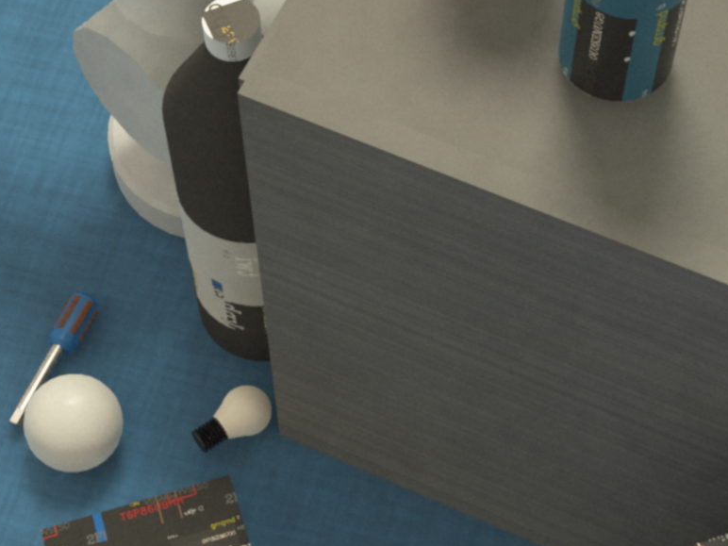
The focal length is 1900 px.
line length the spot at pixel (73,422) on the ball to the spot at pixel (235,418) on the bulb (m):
0.101
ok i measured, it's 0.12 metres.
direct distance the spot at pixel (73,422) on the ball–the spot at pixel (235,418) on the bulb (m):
0.12
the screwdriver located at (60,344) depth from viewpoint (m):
1.45
